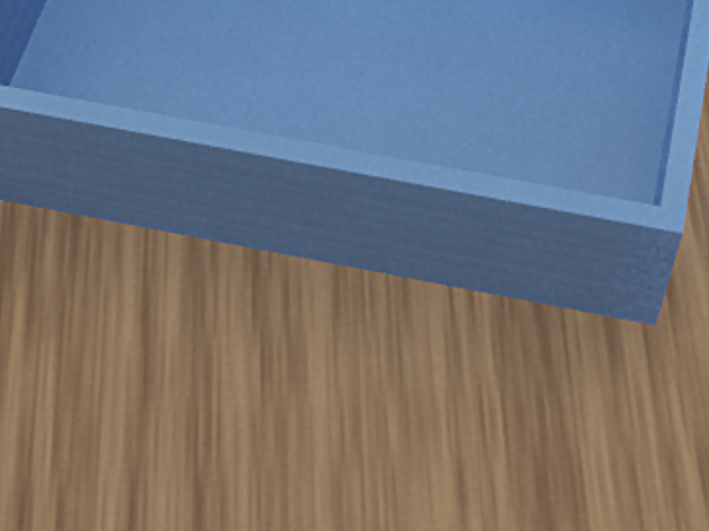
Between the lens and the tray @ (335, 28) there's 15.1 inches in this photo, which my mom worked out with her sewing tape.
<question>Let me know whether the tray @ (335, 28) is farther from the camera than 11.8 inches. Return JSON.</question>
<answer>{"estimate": true}</answer>
